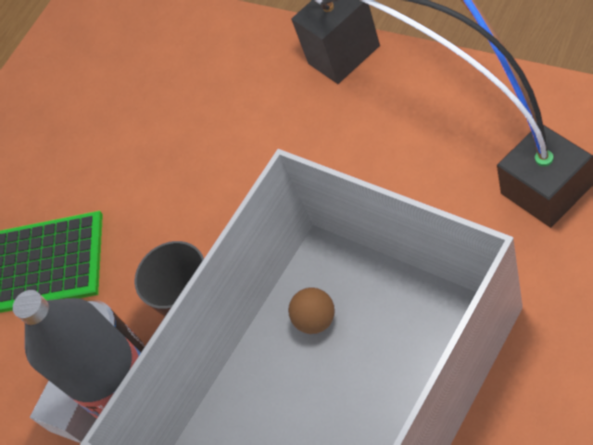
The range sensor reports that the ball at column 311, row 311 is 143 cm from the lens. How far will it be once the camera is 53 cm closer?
90 cm
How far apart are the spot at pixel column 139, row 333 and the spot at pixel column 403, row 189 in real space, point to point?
49 cm
